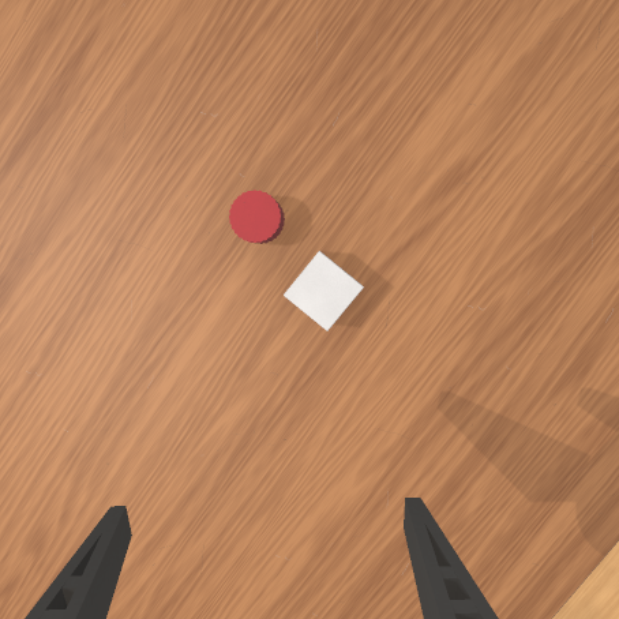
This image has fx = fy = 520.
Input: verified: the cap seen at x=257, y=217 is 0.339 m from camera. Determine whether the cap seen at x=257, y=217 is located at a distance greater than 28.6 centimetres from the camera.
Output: yep
